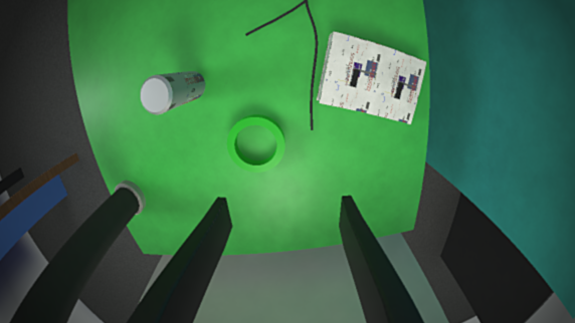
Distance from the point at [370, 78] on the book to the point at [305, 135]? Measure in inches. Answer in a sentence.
The point at [370, 78] on the book and the point at [305, 135] are 6.1 in apart.

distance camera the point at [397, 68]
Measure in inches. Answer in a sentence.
The camera is separated from the point at [397, 68] by 12.8 in.

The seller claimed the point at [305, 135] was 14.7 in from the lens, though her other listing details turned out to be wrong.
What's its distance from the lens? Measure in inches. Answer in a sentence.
The range from the camera to the point at [305, 135] is 16.2 in.

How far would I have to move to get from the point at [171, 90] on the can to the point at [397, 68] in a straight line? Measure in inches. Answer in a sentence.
The straight-line distance between the point at [171, 90] on the can and the point at [397, 68] is 13.6 in.

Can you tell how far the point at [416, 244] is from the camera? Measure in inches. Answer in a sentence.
Relative to the camera, the point at [416, 244] sits at a depth of 62.1 in.

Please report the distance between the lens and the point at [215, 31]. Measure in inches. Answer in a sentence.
Along the camera's viewing axis, the point at [215, 31] is 13.1 in out.

